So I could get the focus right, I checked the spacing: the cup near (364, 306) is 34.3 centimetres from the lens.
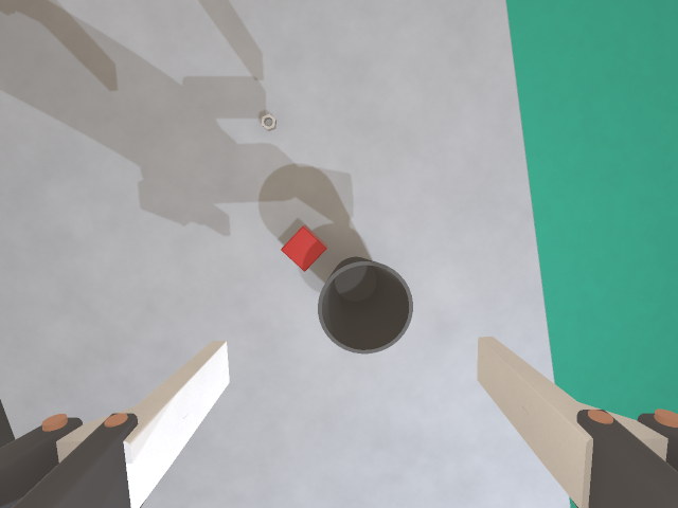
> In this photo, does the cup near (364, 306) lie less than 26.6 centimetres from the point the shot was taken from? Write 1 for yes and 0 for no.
0
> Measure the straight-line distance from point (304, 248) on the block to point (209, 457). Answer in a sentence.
It comes to 28.4 centimetres.
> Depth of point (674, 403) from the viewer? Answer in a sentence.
The camera is 147.5 centimetres from point (674, 403).
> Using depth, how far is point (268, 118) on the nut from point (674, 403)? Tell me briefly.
Straight line: 213.9 centimetres.
